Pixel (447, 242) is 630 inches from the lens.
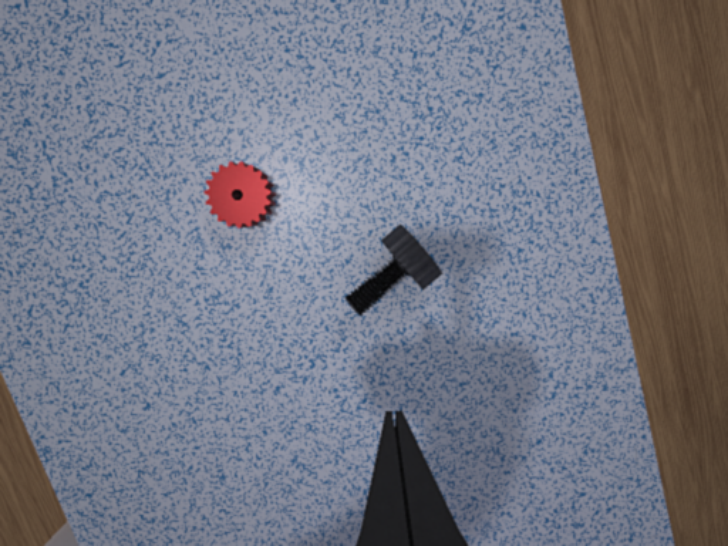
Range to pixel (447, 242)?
630 inches can't be right. It looks like about 12.2 inches.
